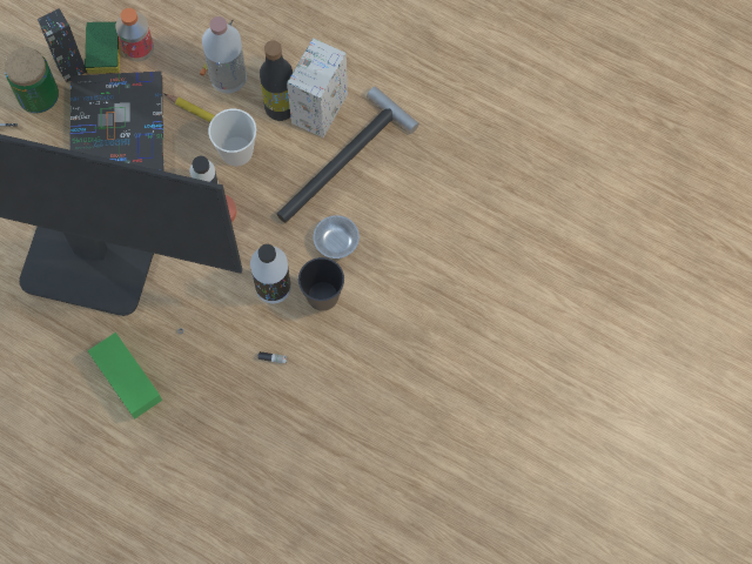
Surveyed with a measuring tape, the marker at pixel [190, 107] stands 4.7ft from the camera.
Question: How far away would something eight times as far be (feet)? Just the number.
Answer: 37.6

